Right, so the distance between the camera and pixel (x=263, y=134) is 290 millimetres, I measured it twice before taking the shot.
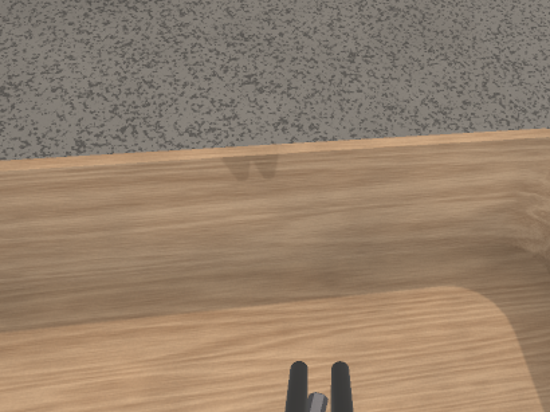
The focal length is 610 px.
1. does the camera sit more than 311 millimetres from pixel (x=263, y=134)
No.
